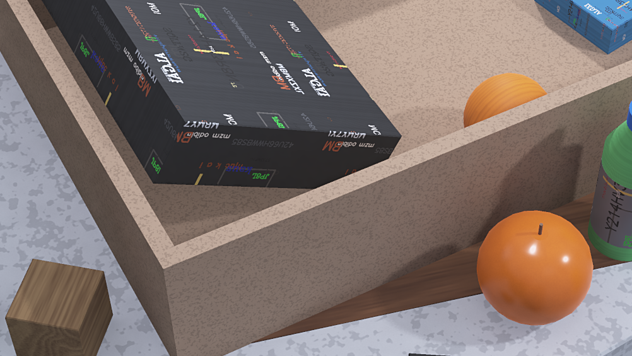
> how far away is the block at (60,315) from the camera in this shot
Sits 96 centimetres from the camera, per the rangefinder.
You said it's 96 centimetres.
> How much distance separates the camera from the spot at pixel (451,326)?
101.3 centimetres.
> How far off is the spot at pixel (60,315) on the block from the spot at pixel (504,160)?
Straight line: 33.3 centimetres.
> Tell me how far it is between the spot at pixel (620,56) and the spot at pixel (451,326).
32.5 centimetres
